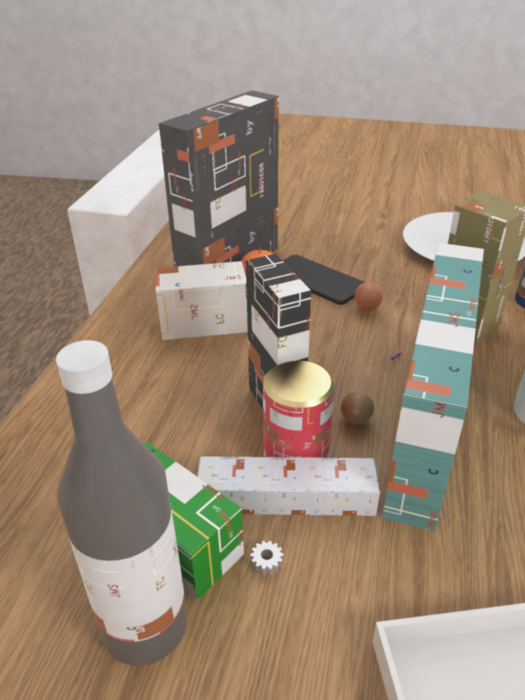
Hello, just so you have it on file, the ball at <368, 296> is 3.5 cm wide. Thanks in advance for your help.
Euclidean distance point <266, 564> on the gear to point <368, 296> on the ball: 39.3 cm
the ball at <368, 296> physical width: 3.5 cm
